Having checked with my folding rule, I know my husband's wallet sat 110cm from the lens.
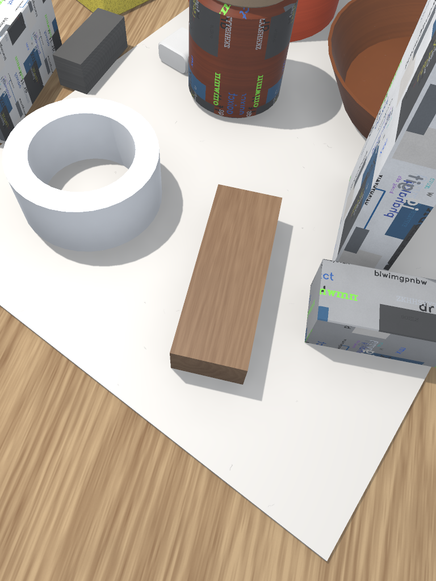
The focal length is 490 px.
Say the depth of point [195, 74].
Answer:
42.1cm
